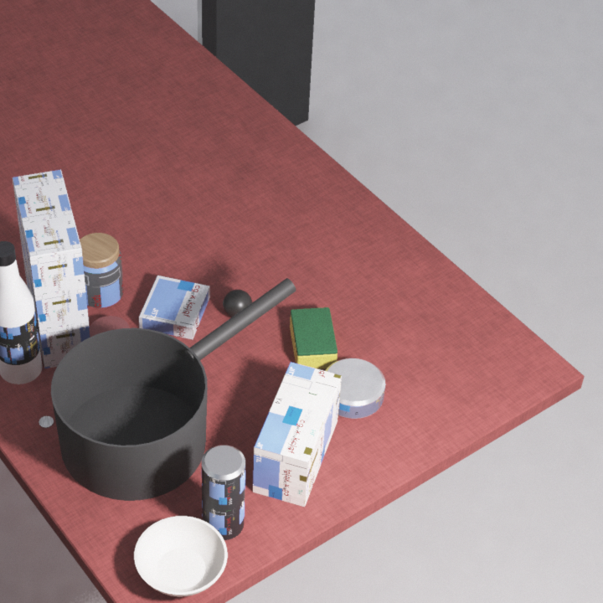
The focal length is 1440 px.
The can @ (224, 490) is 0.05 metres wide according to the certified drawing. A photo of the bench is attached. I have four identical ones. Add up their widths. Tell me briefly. That comes to 0.2 metres.
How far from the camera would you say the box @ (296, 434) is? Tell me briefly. The depth is 1.77 metres.
